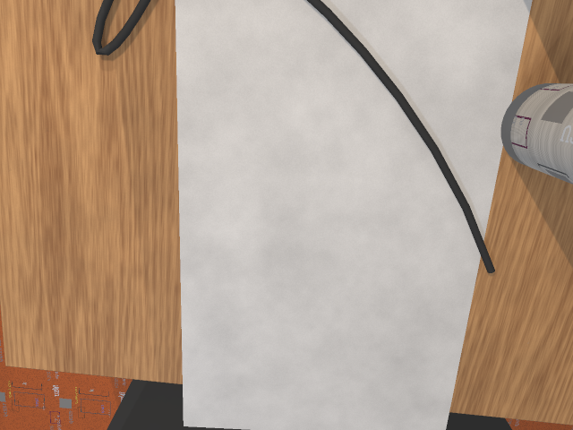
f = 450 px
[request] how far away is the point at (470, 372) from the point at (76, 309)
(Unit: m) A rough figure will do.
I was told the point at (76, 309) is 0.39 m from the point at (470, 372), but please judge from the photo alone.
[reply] A straight line from the point at (76, 309) to the point at (470, 372) would be 0.33 m long.
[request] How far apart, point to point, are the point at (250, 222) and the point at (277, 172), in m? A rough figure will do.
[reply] In the real scene, the point at (250, 222) and the point at (277, 172) are separated by 0.04 m, point to point.
